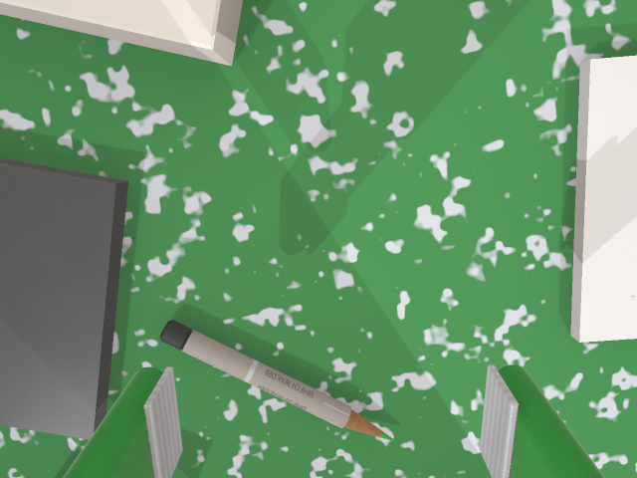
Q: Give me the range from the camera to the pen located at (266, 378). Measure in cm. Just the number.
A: 15.3
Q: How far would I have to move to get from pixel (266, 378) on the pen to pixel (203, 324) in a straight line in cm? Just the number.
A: 2.8
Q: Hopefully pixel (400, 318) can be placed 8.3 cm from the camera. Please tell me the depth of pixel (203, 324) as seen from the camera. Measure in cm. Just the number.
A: 15.7
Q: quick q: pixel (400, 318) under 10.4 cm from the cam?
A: No.
